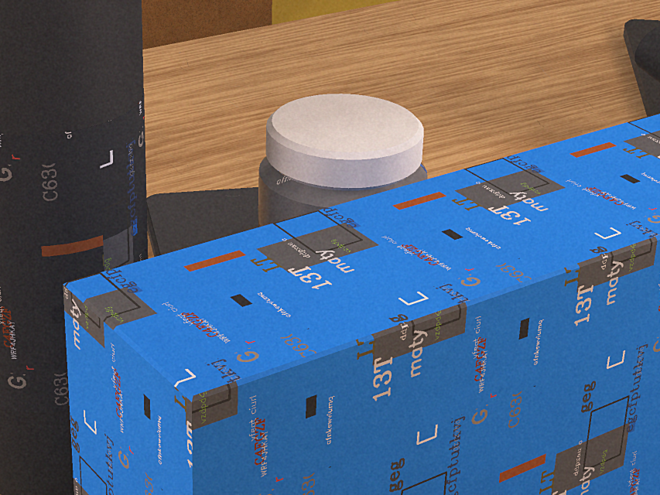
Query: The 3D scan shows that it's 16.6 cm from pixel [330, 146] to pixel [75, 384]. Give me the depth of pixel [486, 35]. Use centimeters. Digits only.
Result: 81.9
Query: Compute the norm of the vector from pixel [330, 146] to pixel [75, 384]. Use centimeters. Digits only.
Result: 16.6
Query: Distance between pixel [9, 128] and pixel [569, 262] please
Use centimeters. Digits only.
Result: 17.5
